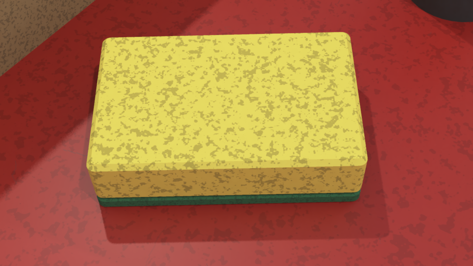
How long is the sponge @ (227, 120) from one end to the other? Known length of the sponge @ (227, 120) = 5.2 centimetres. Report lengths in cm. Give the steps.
Real span ≈ 5.2 cm (your figure)
So the length is 5.2 cm.
